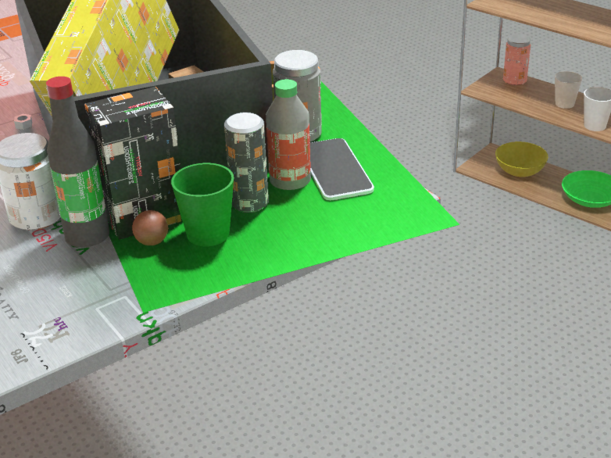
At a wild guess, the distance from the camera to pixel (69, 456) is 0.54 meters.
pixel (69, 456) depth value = 2.29 meters
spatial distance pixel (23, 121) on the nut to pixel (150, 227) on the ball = 0.42 meters
